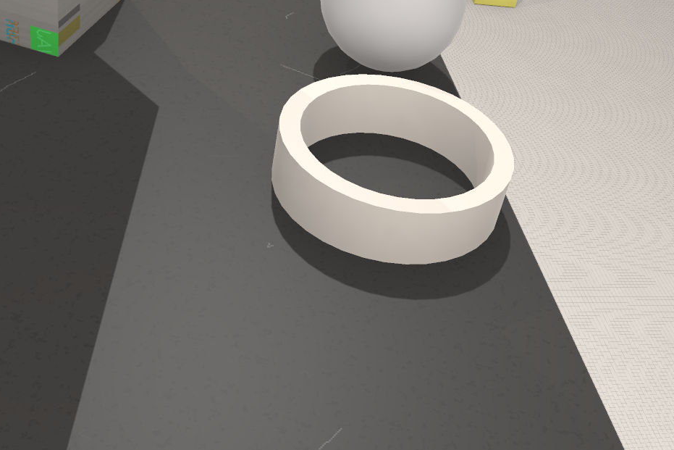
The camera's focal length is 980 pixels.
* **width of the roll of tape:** 3.4 in
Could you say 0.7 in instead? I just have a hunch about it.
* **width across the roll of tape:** 3.4 in
